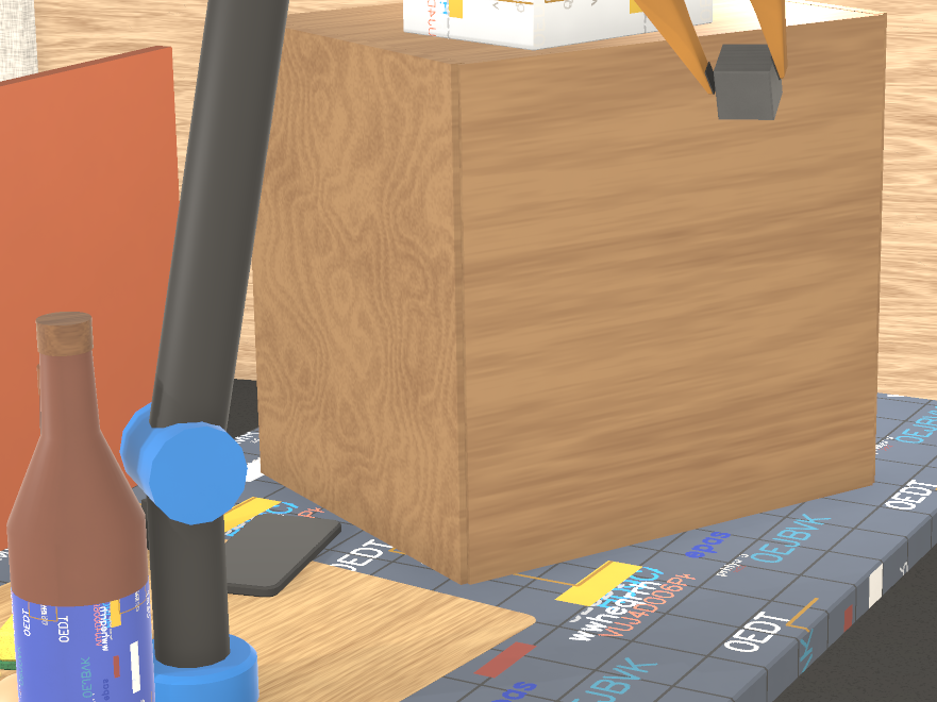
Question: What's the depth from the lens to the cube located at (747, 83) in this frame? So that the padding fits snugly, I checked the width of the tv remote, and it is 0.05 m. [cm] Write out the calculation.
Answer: Actual span ≈ 4.4 cm
Edge pixels: (715, 82), (781, 82)
Span in pixels = 781 - 715 = 66 px
Focal length ≈ 2360 px
Distance from the camera = focal length × actual span / span in pixels = 2360 × 4.4 / 66 = 157.3 cm
